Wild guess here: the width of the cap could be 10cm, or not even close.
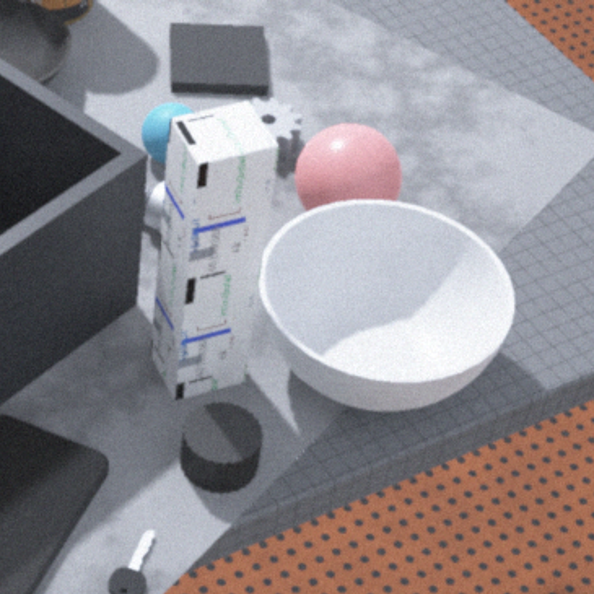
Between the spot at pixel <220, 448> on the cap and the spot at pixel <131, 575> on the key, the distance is 9cm.
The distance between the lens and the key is 93cm.
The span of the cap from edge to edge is 4cm.
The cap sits 96cm from the camera.
